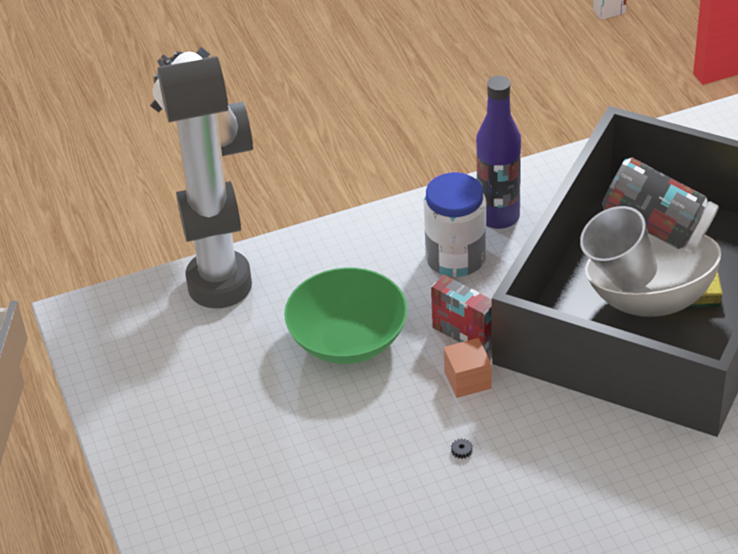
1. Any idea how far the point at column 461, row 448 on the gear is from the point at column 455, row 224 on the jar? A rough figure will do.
about 0.3 m
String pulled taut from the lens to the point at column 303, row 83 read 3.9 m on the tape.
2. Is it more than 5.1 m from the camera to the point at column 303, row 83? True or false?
false
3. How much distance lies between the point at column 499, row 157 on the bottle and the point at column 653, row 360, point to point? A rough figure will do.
about 0.4 m
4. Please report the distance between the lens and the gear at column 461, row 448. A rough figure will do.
about 2.1 m
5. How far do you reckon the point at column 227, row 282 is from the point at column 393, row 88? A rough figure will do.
about 1.6 m
